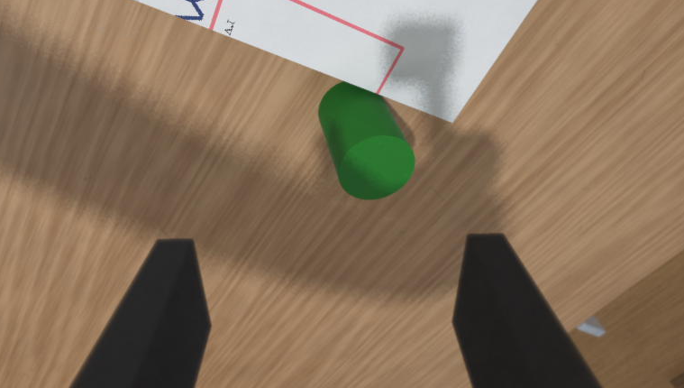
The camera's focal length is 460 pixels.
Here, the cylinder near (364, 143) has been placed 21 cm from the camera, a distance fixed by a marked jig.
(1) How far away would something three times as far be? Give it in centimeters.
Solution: 63 cm
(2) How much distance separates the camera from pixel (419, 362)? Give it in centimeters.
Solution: 47 cm
